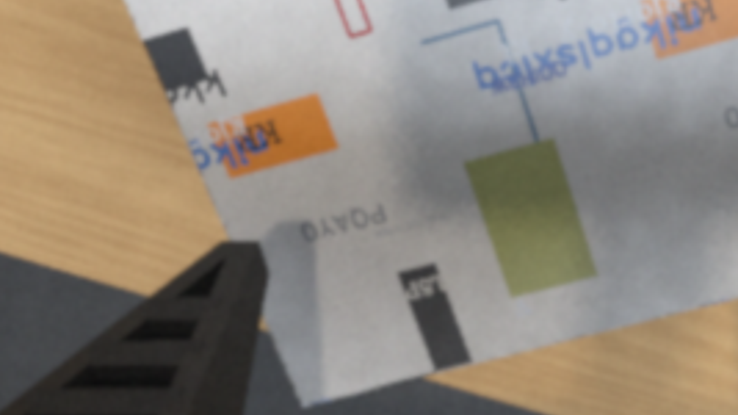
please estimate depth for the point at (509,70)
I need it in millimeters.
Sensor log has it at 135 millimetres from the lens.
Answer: 135 millimetres.
